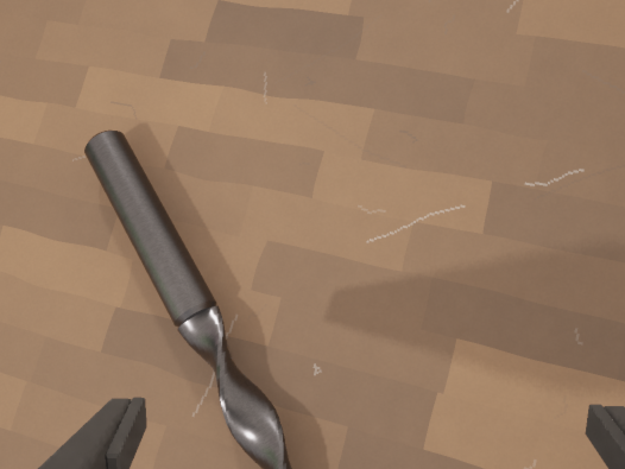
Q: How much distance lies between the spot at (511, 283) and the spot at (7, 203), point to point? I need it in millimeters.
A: ~139 mm
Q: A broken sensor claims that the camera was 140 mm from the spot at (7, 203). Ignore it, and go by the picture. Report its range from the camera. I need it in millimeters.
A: ~202 mm
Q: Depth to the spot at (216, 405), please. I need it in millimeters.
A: ~175 mm
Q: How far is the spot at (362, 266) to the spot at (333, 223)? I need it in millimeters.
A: ~13 mm
